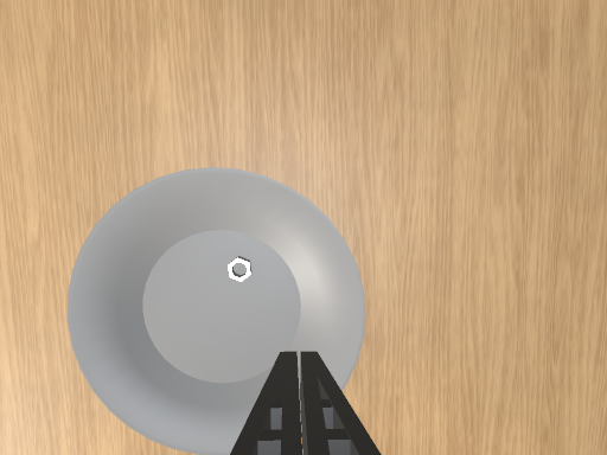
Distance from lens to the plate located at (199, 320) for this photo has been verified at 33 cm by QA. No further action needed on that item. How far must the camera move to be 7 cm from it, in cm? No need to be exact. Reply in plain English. That comes to 26 cm.
